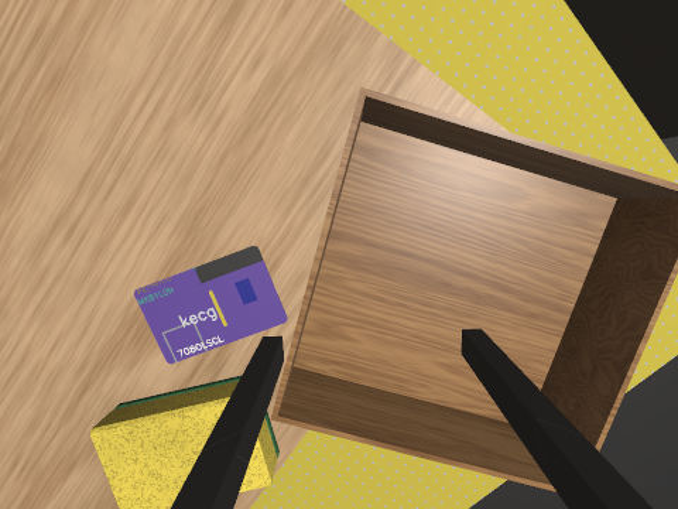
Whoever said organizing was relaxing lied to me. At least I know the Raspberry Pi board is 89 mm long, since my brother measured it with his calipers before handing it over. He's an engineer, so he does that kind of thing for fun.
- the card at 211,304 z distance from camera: 231 mm
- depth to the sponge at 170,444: 215 mm
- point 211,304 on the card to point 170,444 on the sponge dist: 85 mm
